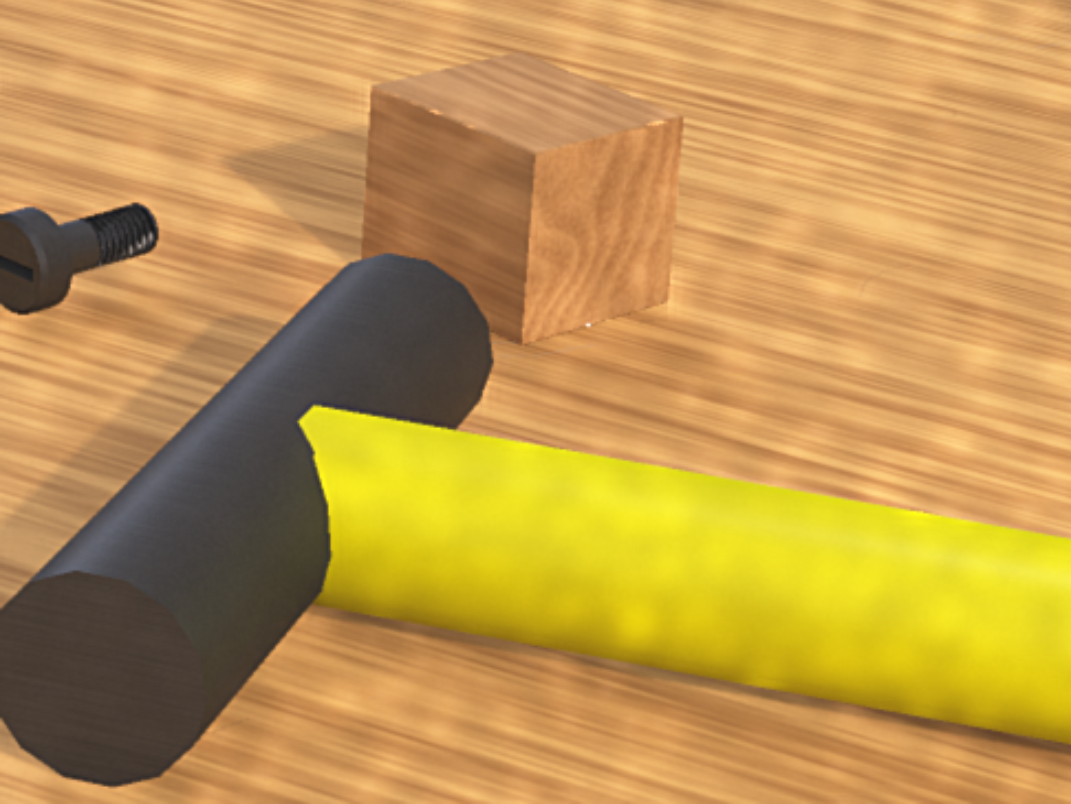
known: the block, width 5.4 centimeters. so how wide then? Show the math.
Physical size ≈ 5.4 cm (from the question)
So the width is 5.4 cm.
